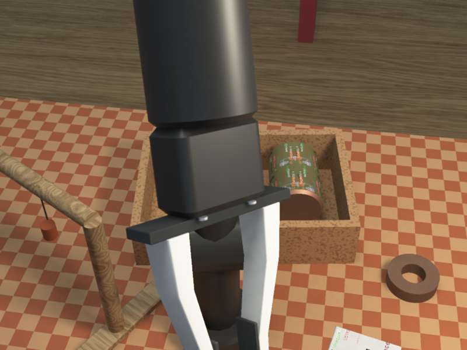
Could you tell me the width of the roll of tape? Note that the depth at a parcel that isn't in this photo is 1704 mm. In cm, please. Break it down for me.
Distance from the camera ≈ 85.7 cm
Edges: (387, 269), (437, 286)
Apparent size = √((437 - 387)² + (286 - 269)²) = 53 px
Focal length ≈ 650 px
Actual size = distance from the camera · apparent size / focal length = 85.7 · 53 / 650 = 7.0 cm
